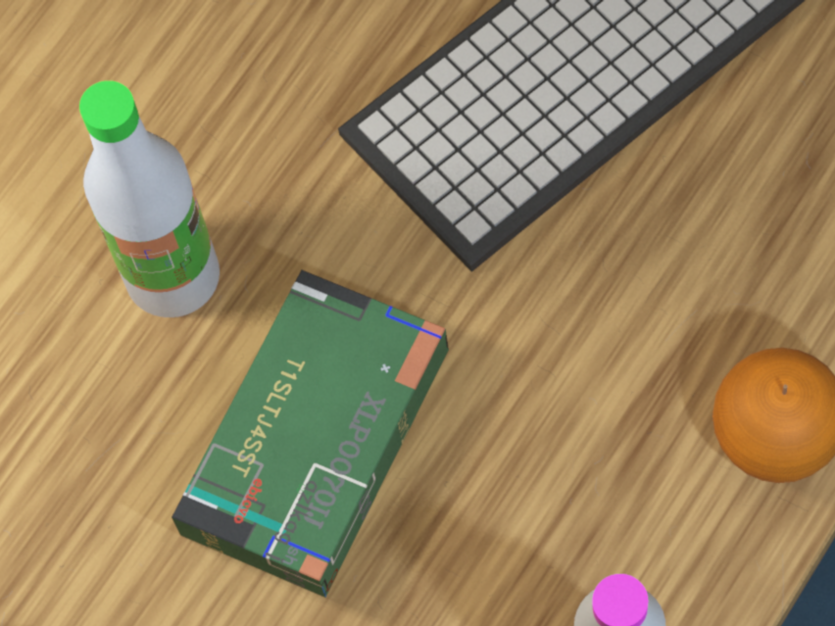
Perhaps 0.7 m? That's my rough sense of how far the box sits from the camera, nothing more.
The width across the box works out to 0.1 m.
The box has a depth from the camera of 1.6 m.
